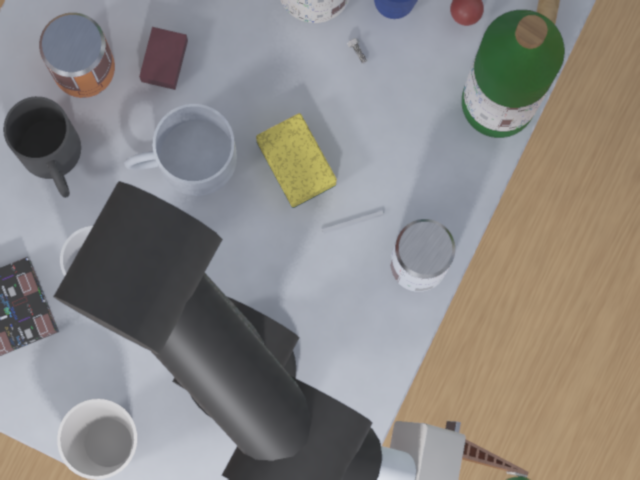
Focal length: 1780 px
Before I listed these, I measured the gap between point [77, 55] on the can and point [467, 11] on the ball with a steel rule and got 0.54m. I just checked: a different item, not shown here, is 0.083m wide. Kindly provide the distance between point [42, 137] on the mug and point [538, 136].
1.24m

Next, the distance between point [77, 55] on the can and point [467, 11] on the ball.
0.54m

